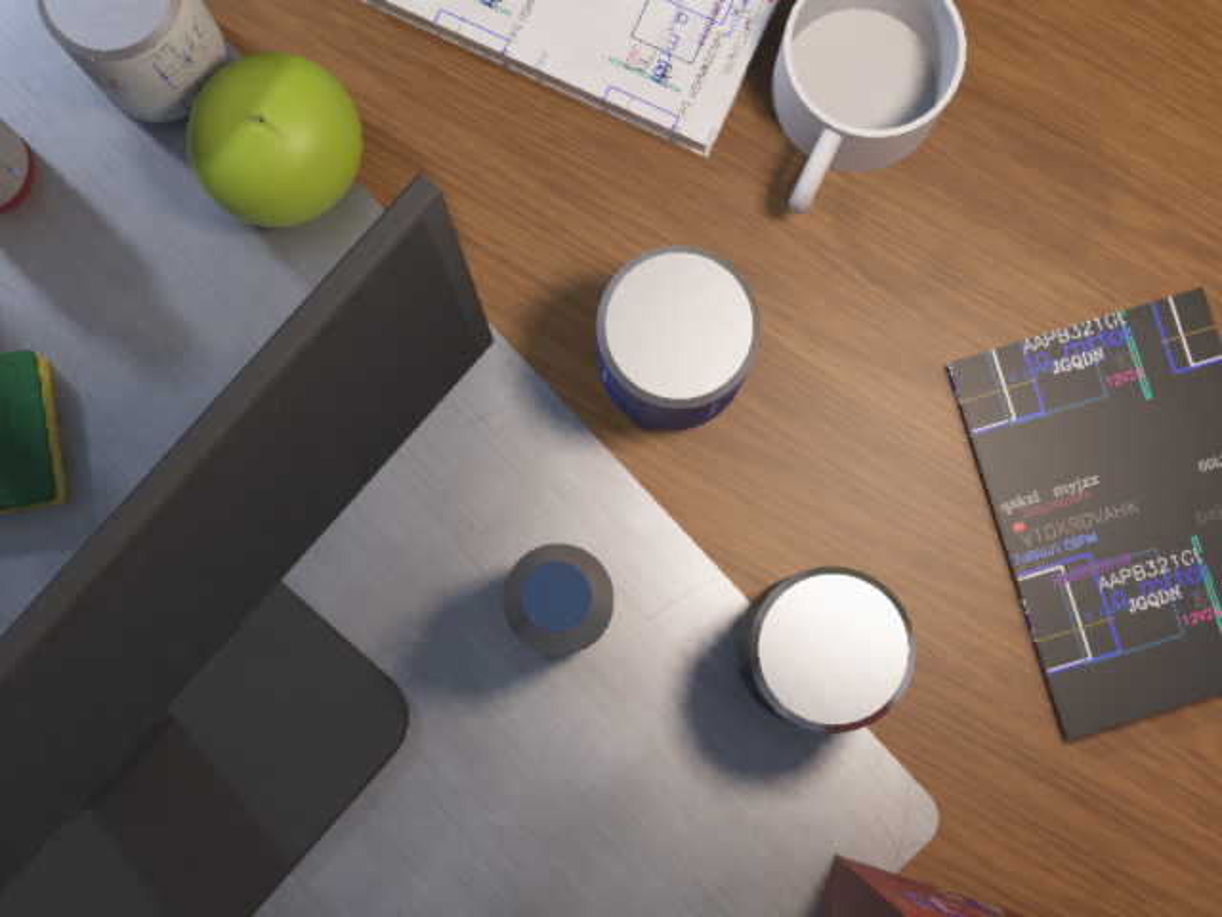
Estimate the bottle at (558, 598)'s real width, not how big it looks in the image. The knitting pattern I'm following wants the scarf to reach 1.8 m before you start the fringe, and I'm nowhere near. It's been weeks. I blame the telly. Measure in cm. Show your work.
Depth ≈ 97.6 cm
Endpoints: (503, 598), (613, 598)
Size in pixels = 613 - 503 = 110 px
Focal length ≈ 2210 px
True size = depth · size in pixels / focal length = 97.6 · 110 / 2210 = 4.9 cm
